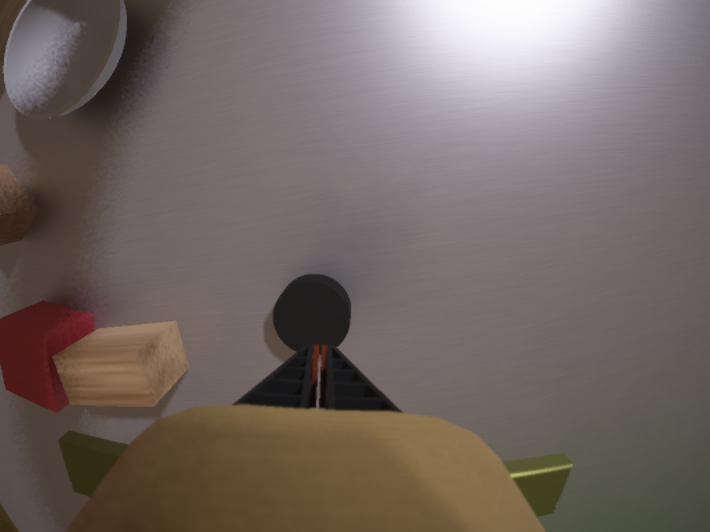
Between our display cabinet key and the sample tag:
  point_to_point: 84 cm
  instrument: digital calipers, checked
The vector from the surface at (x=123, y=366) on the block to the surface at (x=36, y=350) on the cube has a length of 6.3 cm.
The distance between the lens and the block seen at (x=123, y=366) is 17 cm.
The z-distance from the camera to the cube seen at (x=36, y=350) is 17 cm.
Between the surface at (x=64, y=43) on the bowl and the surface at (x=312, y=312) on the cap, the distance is 22.6 cm.
